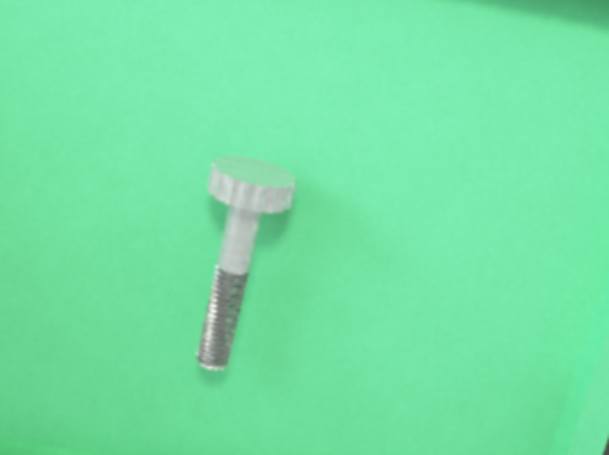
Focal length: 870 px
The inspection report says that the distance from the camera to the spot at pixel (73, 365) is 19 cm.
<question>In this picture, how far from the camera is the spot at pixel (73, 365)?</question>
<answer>19 cm</answer>
